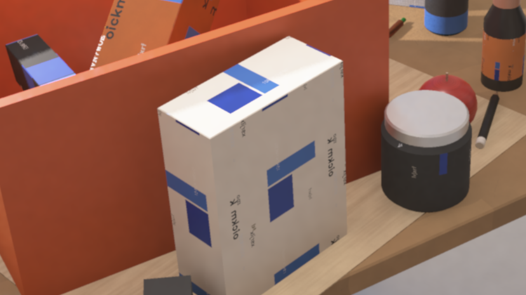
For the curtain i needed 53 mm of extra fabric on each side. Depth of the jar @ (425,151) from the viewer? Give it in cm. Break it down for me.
Physical span ≈ 12.1 cm
Edge pixels: (426, 90), (426, 212)
Span in pixels = 212 − 90 = 122 px
Focal length ≈ 1140 px
Depth = focal length × physical span ÷ span in pixels = 1140 × 12.1 ÷ 122 = 113.1 cm
